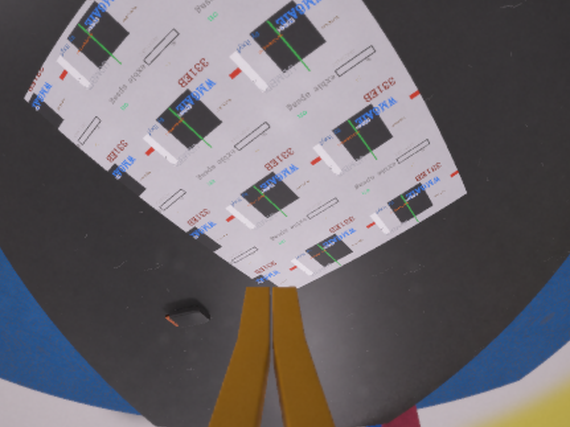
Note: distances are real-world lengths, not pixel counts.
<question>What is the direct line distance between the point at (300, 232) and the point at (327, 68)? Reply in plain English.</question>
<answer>My estimate is 13.8 cm.</answer>
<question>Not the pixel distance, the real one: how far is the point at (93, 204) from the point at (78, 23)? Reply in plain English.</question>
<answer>Looks like 14.8 cm.</answer>
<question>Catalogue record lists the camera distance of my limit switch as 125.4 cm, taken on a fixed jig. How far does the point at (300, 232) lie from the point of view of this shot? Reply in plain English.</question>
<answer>Around 27.5 cm.</answer>
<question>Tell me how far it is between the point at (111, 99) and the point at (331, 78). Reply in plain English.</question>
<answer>roughly 14.3 cm</answer>
